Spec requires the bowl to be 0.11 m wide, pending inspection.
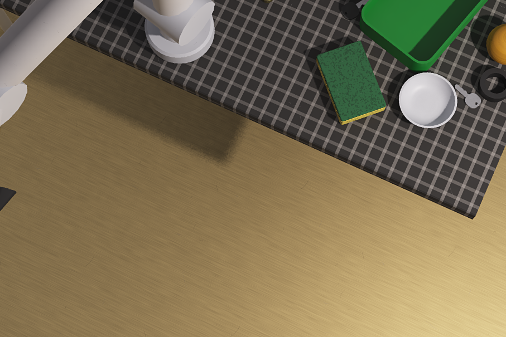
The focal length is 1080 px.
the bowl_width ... 0.08 m
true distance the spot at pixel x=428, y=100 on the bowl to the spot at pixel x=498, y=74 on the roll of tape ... 0.11 m
